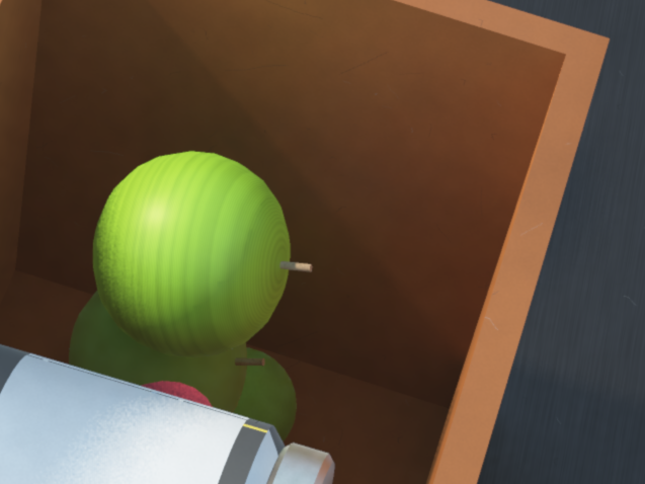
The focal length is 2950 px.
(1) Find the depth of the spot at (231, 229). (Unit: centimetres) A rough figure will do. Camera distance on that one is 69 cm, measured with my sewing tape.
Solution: 69 cm
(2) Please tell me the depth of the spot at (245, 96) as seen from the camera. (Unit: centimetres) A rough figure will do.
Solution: roughly 75 cm
